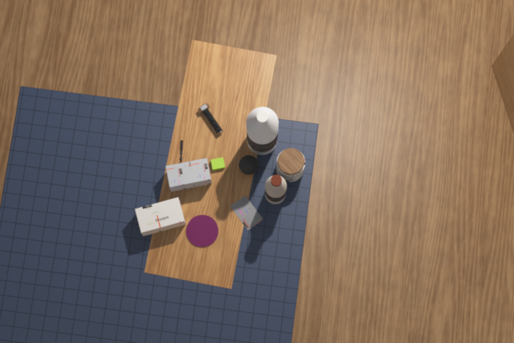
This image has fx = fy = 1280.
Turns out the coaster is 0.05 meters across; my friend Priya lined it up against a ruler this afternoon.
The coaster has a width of 0.05 meters.
